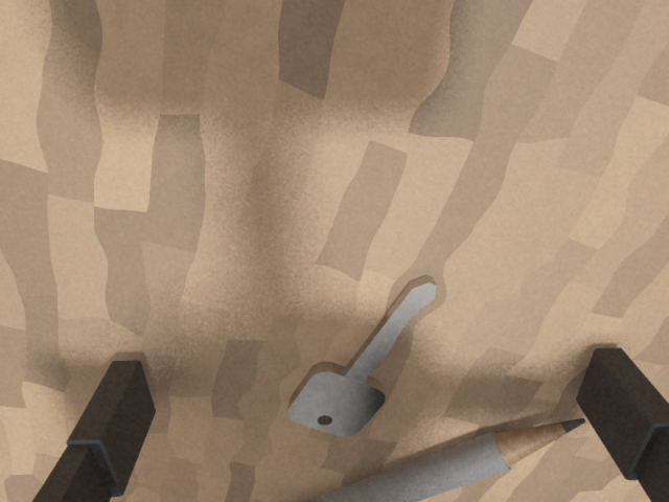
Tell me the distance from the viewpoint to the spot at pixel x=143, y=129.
7.8 cm
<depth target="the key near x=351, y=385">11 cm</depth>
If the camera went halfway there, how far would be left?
5.5 cm
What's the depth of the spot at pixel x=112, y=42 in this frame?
7.2 cm
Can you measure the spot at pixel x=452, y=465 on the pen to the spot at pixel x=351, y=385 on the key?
4 cm
